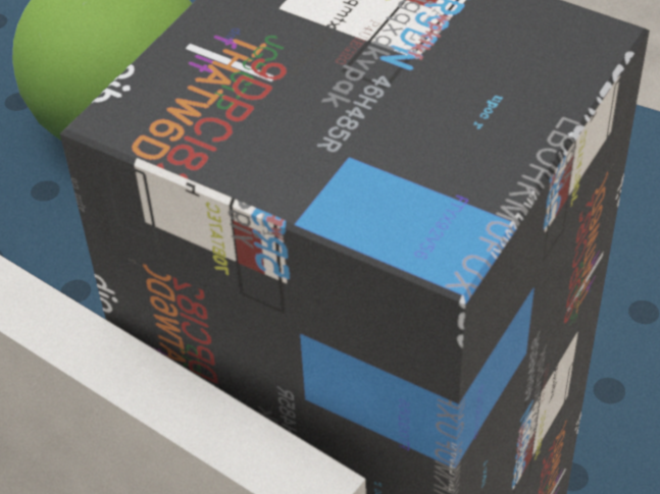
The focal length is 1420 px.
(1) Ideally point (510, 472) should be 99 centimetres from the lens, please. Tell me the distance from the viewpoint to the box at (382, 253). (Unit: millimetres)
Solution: 205mm
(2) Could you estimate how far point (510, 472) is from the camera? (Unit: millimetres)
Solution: 273mm
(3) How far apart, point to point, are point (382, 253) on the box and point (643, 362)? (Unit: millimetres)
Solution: 270mm
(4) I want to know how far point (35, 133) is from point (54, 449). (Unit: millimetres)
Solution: 276mm
